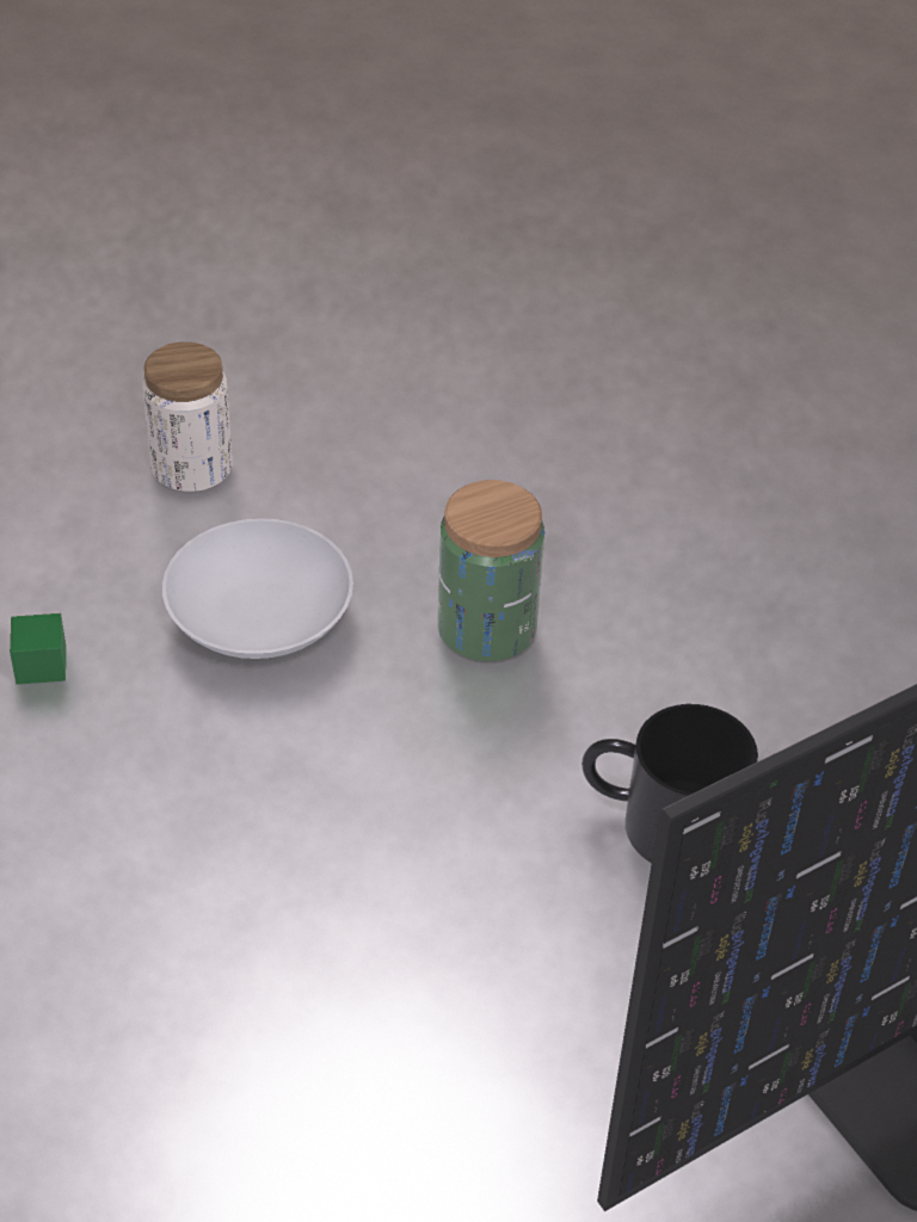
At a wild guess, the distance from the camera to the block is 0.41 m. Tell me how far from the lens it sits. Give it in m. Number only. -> 1.52
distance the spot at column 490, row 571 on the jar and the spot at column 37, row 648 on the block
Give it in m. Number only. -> 0.35
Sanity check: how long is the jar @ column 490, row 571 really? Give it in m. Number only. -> 0.14
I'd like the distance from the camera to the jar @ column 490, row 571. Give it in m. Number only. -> 1.5
